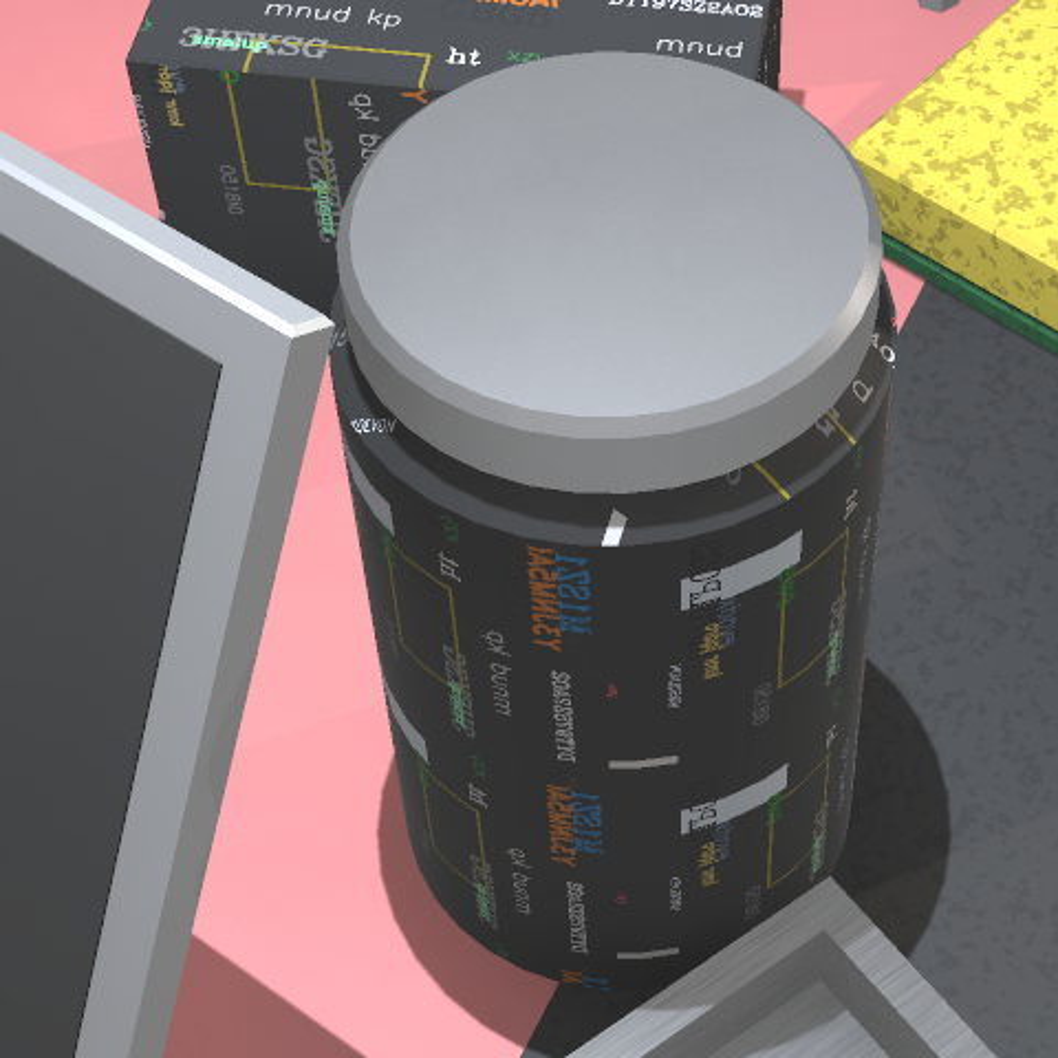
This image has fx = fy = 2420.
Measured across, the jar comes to 77 millimetres.
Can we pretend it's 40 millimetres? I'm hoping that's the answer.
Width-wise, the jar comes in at 77 millimetres.
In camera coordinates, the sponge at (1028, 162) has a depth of 522 millimetres.
